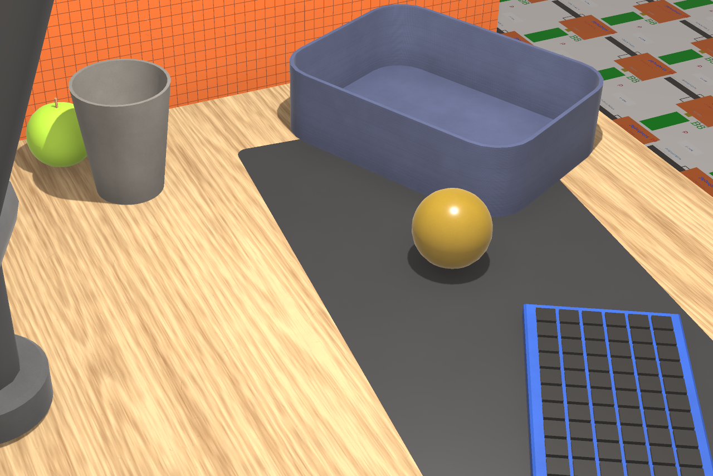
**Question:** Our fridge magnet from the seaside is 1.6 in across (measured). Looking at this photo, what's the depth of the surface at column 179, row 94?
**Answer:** 52.2 in

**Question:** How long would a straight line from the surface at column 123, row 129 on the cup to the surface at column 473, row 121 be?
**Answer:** 15.2 in

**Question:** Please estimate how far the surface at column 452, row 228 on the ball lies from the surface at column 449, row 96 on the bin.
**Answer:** 13.1 in

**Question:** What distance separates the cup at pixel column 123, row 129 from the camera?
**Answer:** 42.5 in

